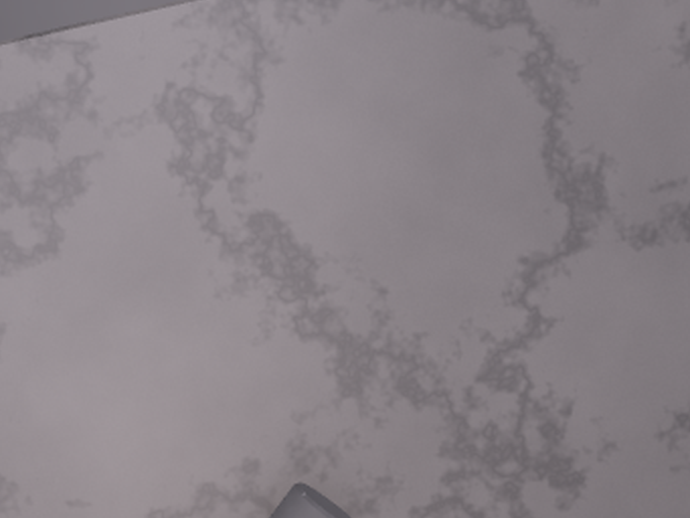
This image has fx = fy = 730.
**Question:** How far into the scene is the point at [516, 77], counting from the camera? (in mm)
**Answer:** 235

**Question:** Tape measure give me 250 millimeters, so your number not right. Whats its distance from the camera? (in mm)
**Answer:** 250

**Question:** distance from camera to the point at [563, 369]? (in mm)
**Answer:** 250

